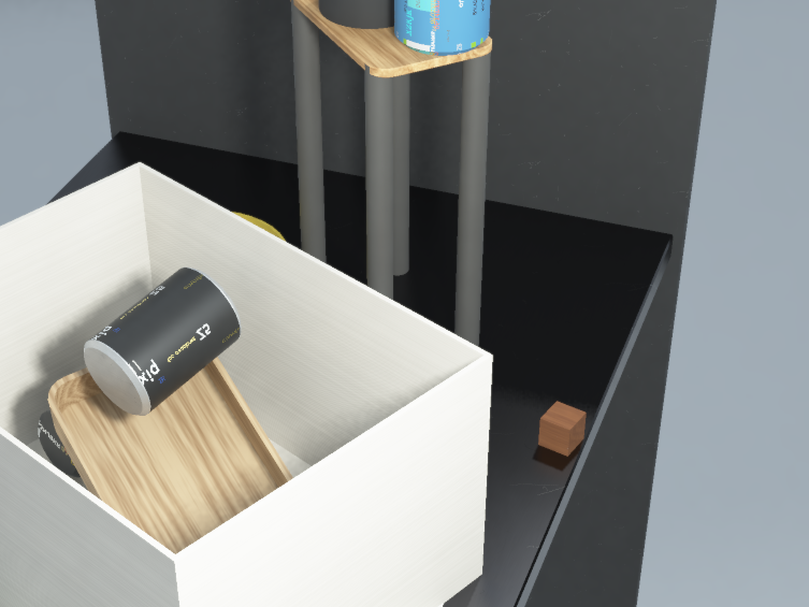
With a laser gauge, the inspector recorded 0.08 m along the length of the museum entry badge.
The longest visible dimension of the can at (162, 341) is 0.12 m.
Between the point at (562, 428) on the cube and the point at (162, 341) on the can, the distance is 0.36 m.
